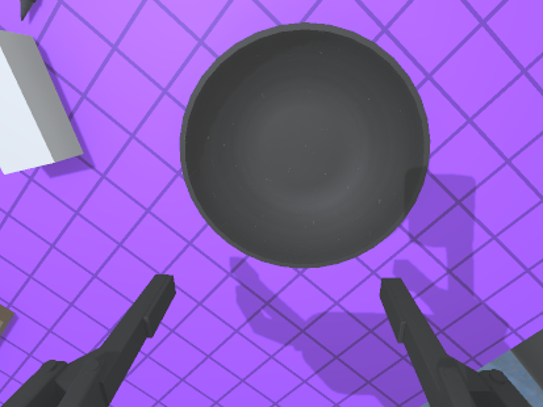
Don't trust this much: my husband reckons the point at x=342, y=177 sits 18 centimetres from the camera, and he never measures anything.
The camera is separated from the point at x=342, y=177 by 19.7 centimetres.
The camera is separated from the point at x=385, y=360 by 25.4 centimetres.
